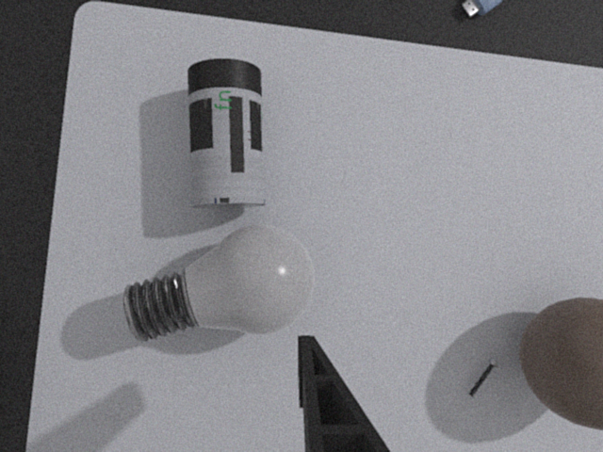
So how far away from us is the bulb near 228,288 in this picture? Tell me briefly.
Maybe 176 millimetres.
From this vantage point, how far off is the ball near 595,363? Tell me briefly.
Roughly 183 millimetres from the viewpoint.
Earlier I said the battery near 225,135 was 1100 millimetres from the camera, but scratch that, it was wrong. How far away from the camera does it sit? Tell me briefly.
Somewhere near 188 millimetres.
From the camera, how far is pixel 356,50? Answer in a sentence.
The camera is 229 millimetres from pixel 356,50.
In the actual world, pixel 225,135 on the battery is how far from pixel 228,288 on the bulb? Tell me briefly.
63 millimetres
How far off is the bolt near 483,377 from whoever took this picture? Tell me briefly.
Looks like 228 millimetres.
